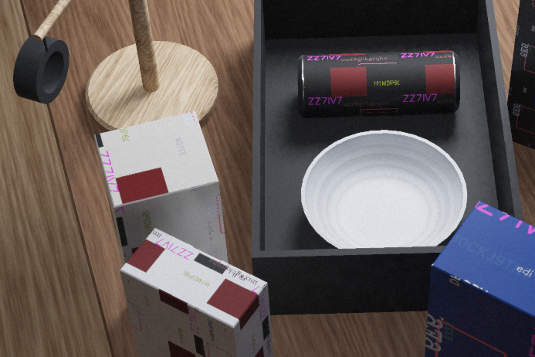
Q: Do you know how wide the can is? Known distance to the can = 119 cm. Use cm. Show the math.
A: Depth: about 119.0 cm (from the question)
Opposite edges: (378, 52), (379, 115)
Size in the image = sqrt((379 - 378)^2 + (115 - 52)^2) = 63 px
Focal length: about 1430 px
True size = depth * size in the image / focal length = 119.0 * 63 / 1430 = 5.2 cm
